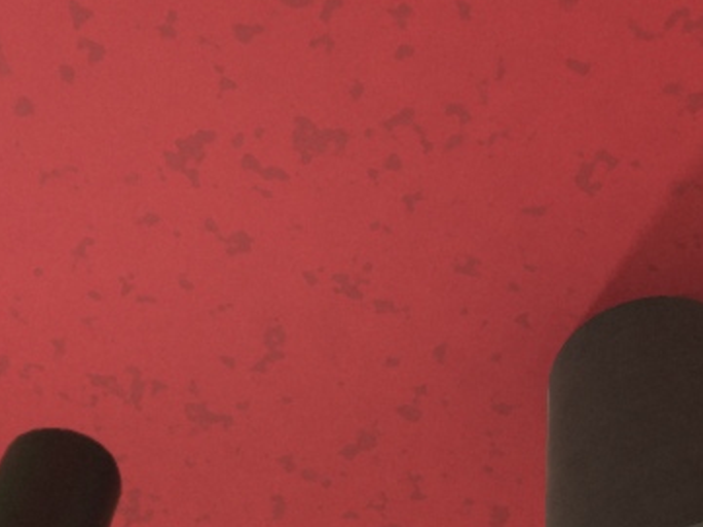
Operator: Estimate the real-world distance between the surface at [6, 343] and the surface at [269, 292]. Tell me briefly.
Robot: About 7.9 centimetres.
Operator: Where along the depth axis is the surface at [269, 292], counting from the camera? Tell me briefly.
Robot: Depth: 23.5 centimetres.
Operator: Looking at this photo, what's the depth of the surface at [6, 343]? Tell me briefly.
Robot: The camera is 24.9 centimetres from the surface at [6, 343].
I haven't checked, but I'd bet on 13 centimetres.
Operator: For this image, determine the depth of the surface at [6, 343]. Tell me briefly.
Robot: Somewhere near 24.9 centimetres.
